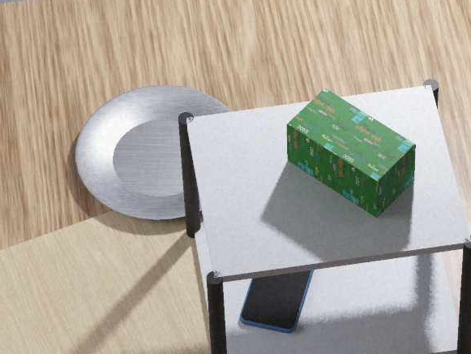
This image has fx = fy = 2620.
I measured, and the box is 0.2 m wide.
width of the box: 0.2 m
